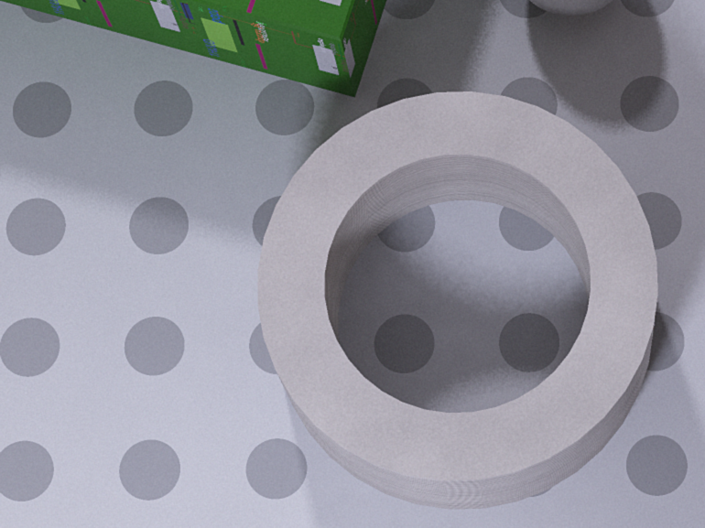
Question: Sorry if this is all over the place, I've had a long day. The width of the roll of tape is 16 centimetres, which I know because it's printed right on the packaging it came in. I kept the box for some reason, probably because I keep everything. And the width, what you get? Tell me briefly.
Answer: The physical width of the roll of tape comes out to 16 centimetres.

